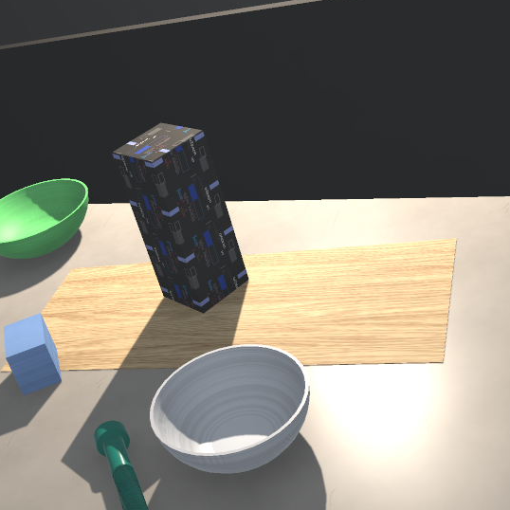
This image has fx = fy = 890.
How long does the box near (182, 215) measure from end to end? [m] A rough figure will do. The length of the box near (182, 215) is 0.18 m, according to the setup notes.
0.18
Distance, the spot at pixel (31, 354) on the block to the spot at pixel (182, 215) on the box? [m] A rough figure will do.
0.19
